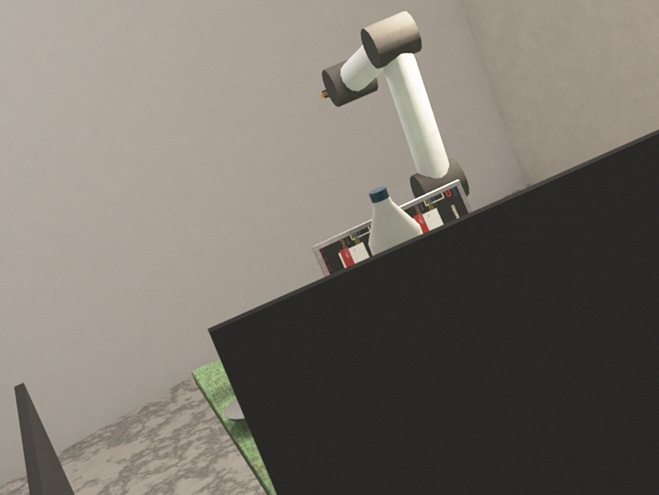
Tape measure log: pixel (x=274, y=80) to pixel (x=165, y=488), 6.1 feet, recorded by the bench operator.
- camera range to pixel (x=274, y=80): 18.6 feet.
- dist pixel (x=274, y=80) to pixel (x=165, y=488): 6.1 feet.
